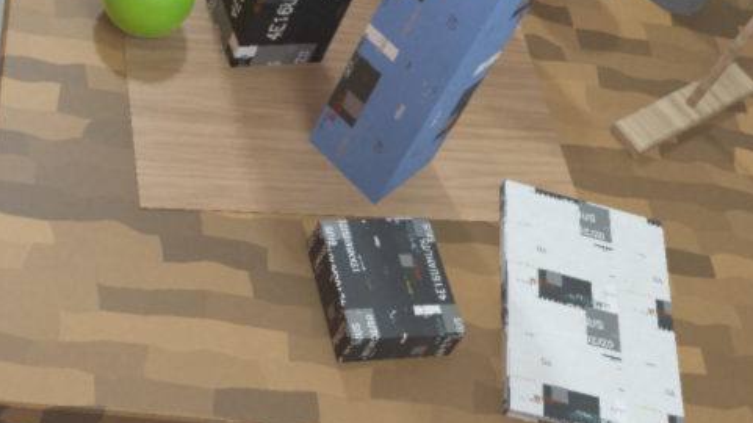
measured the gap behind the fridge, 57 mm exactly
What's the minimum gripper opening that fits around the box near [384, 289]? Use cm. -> Measured across, the box near [384, 289] comes to 8.3 cm.
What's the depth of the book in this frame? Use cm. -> Seen from the camera, the book lies at a depth of 94.2 cm.
